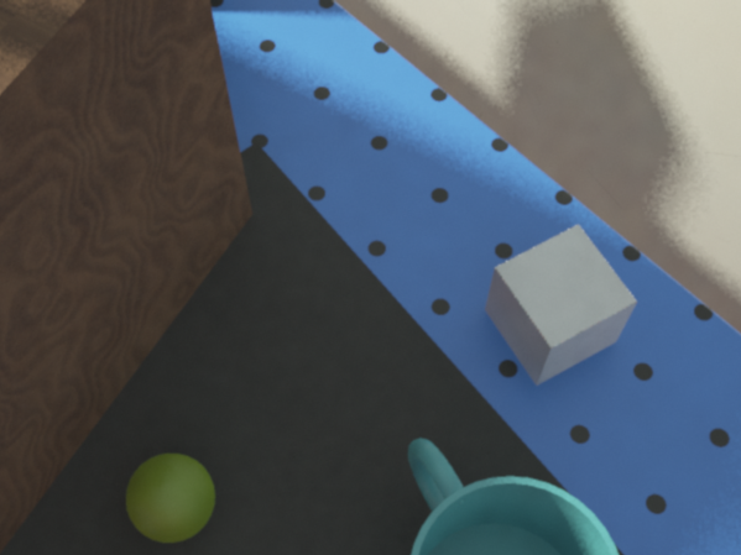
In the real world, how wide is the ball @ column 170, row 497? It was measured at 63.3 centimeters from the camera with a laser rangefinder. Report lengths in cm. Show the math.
Distance ≈ 63.3 cm (from the question)
Edges: (126, 498), (214, 498)
Apparent size = 214 - 126 = 88 px
Focal length ≈ 1050 px
Actual size = distance × apparent size / focal length = 63.3 × 88 / 1050 = 5.3 cm
